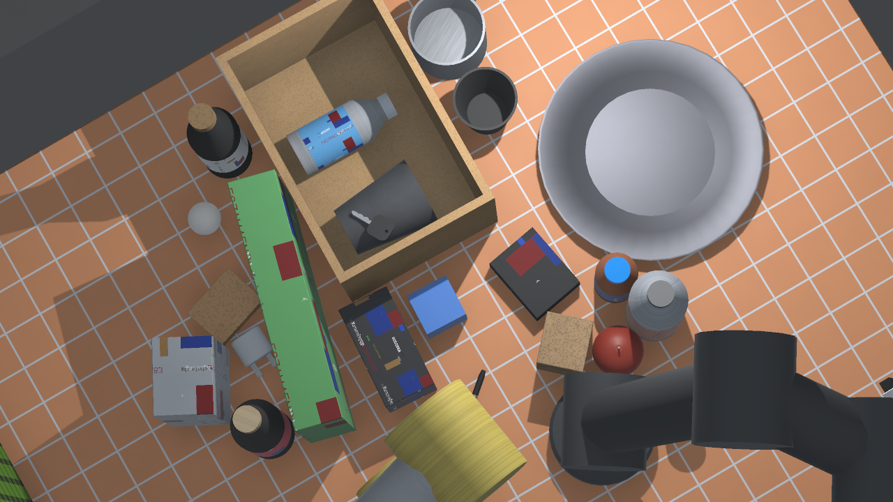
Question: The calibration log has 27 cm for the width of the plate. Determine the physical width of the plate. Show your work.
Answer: True size = 27.0 cm (as stated)
There's nothing to calculate: the width is 27.0 cm.
